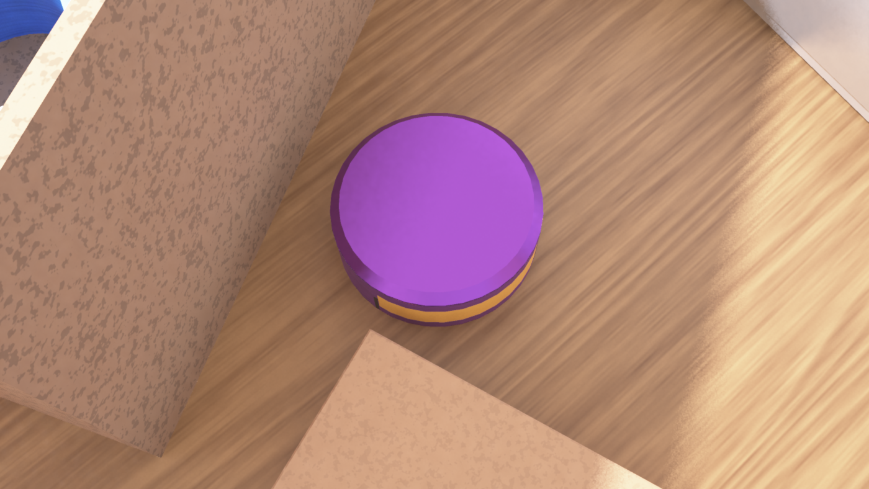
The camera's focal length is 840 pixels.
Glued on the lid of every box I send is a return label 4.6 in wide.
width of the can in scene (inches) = 3.3
